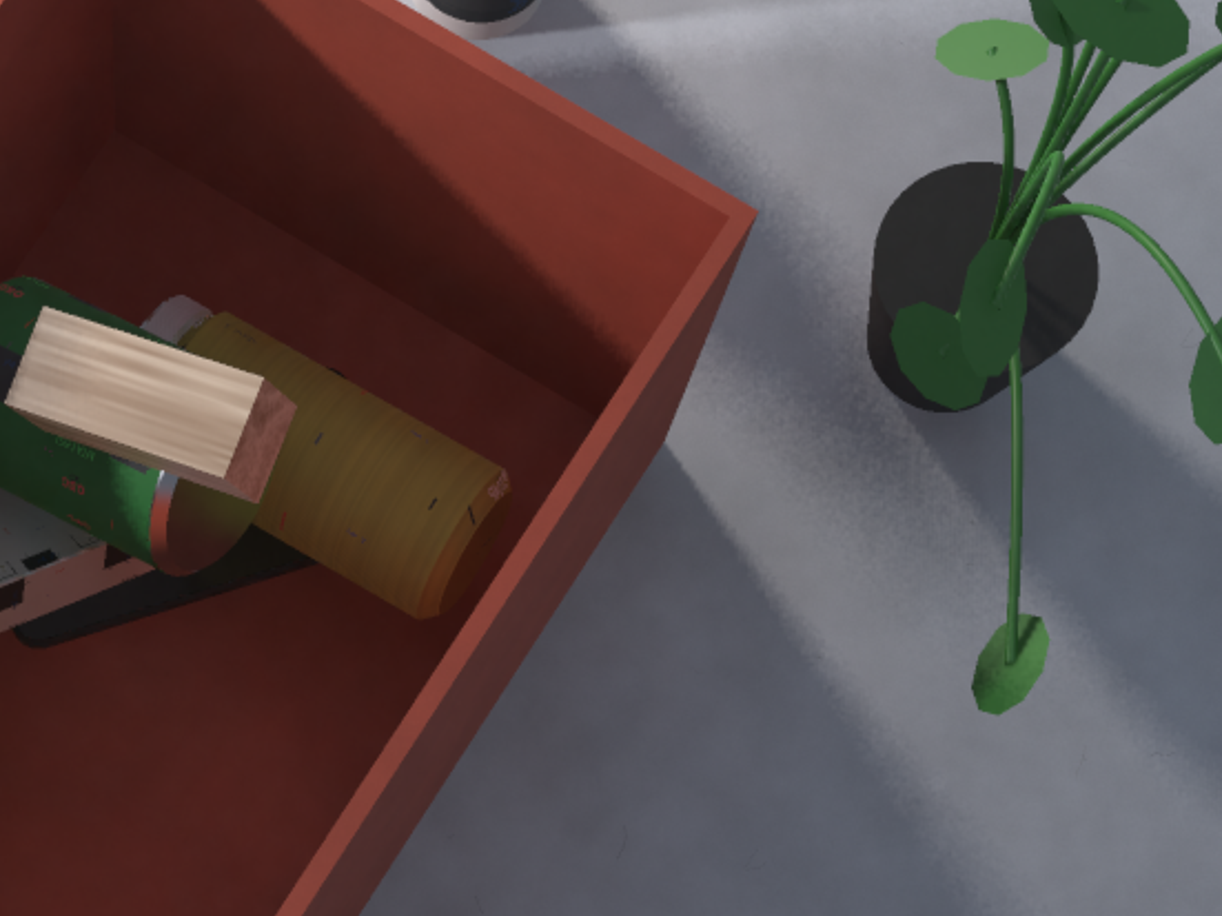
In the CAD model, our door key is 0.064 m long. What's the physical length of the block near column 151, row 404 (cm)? 9.3 cm
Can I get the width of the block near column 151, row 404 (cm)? 4 cm
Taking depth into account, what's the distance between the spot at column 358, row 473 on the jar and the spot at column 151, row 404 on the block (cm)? 12.5 cm
